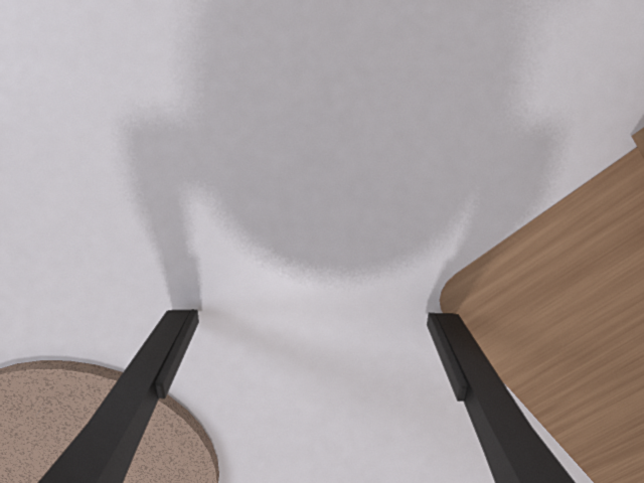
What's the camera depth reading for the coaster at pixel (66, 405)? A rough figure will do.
13 centimetres
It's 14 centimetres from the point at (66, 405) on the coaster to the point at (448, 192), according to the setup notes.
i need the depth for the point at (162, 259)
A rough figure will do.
12 centimetres
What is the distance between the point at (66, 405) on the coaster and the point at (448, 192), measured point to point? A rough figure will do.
14 centimetres
